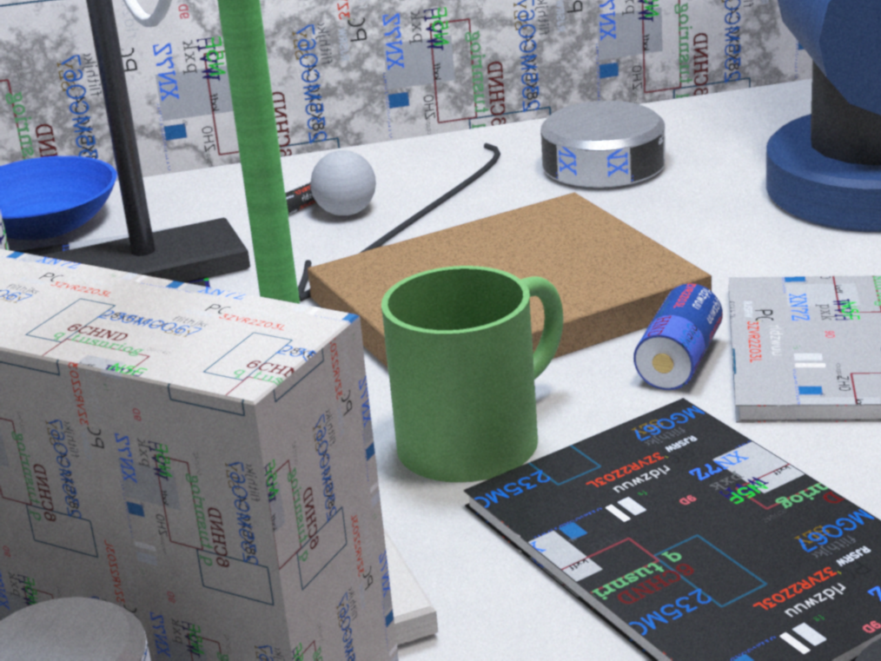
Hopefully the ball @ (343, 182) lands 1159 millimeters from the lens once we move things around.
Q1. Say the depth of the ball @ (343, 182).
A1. ~1063 millimeters

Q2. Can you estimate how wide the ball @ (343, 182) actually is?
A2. ~42 millimeters

